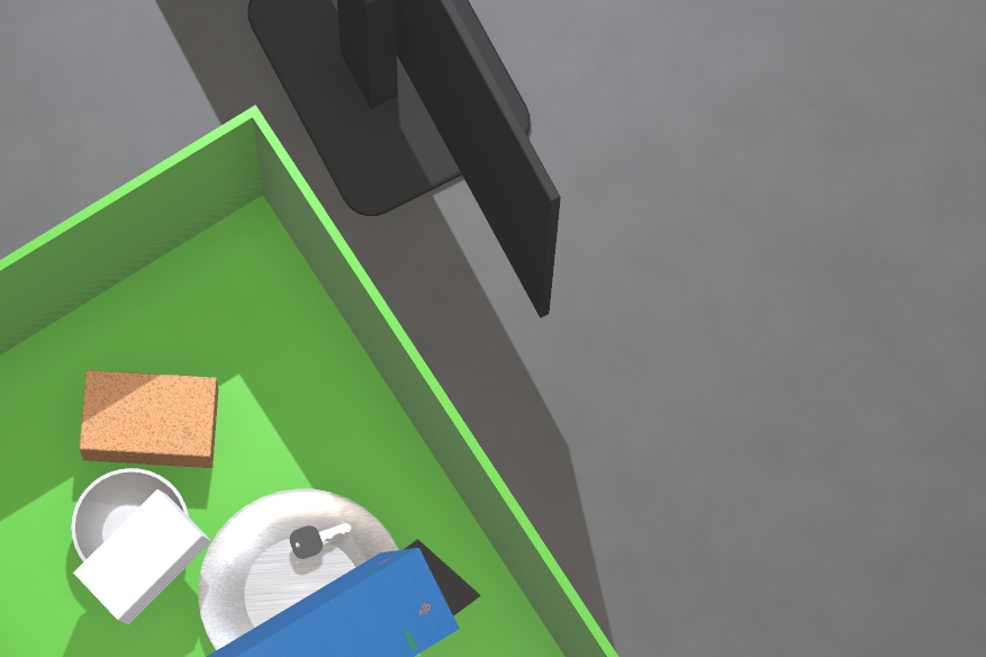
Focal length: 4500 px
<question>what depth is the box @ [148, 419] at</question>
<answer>11.8 ft.</answer>
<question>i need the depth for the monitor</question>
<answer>11.8 ft.</answer>
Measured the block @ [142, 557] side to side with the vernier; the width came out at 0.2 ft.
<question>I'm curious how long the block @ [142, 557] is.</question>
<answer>0.3 ft.</answer>
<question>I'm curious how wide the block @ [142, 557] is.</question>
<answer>0.2 ft.</answer>
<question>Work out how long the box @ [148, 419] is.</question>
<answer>0.4 ft.</answer>
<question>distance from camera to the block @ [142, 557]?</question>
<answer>11.9 ft.</answer>
